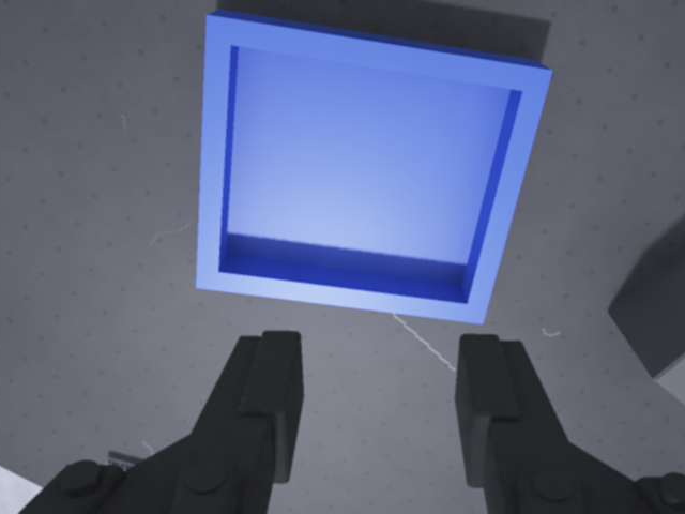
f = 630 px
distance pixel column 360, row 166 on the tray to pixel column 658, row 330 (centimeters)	11
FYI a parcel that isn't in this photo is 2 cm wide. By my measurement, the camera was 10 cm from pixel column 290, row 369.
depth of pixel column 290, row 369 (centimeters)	10
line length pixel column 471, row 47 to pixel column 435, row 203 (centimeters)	5
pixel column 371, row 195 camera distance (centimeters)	21
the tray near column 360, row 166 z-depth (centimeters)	21
